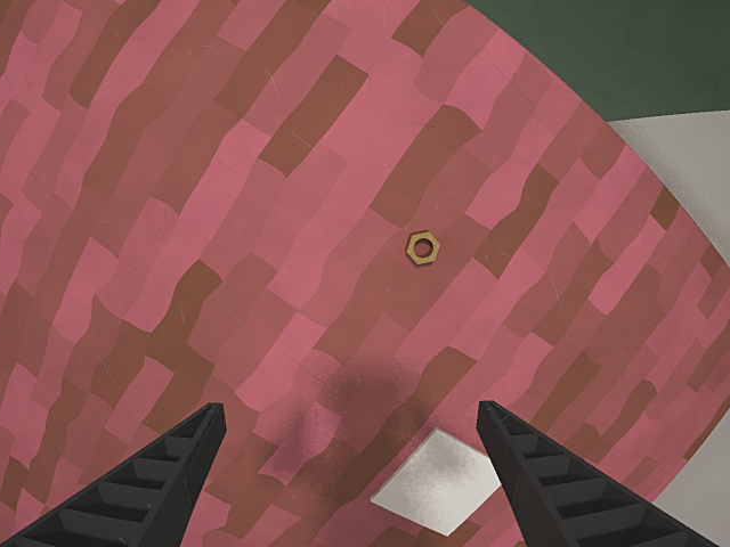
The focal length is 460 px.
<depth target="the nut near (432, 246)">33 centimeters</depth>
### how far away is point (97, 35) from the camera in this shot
It's 28.6 centimeters away.

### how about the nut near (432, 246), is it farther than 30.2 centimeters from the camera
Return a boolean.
True

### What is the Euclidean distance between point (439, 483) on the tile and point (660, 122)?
Straight line: 134.4 centimeters.

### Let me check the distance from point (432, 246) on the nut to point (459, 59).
It comes to 14 centimeters.

